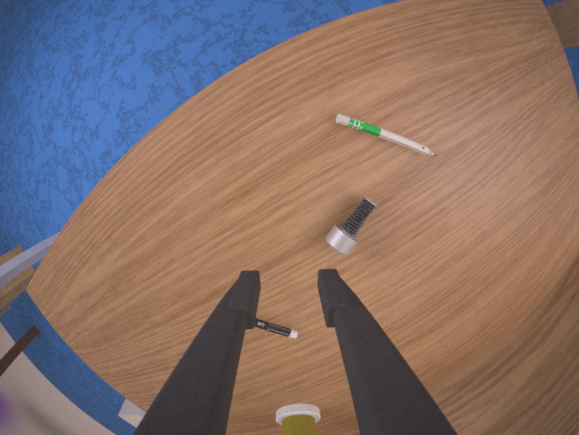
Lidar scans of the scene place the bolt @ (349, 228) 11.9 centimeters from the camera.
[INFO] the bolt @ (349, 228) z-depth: 11.9 centimeters
